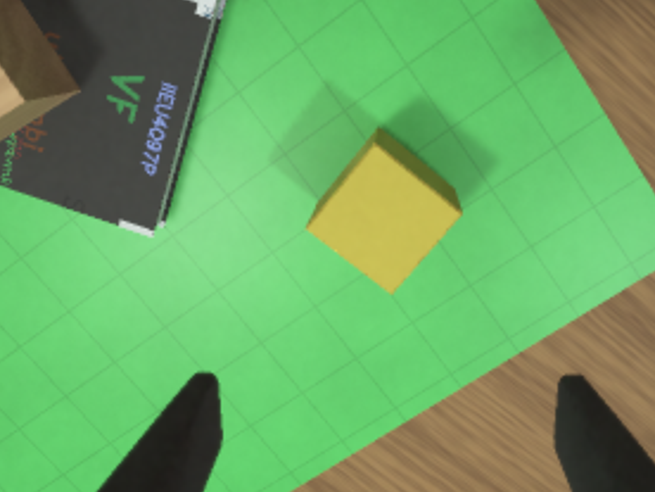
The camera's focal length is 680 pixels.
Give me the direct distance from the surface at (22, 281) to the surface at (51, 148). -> It's about 7 centimetres.
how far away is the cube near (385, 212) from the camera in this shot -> 26 centimetres from the camera.
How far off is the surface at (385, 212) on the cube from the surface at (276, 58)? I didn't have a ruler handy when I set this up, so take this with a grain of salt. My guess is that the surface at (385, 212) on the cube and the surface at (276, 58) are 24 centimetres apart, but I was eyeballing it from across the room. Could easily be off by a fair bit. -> Around 8 centimetres, point to point.
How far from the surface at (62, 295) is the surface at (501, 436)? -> Roughly 22 centimetres in a straight line.
